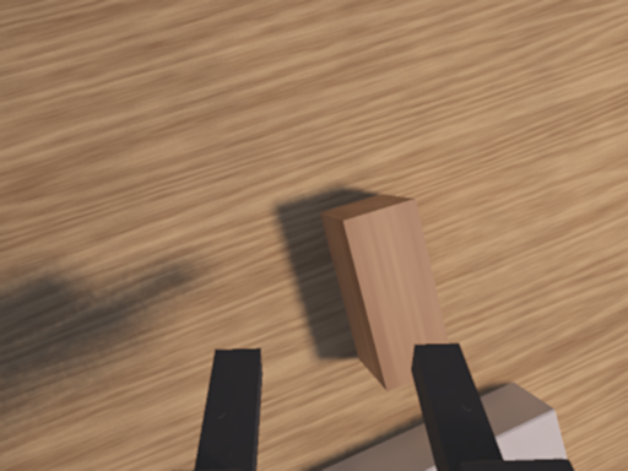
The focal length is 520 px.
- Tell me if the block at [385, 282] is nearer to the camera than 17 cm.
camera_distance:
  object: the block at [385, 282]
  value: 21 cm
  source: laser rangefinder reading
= no
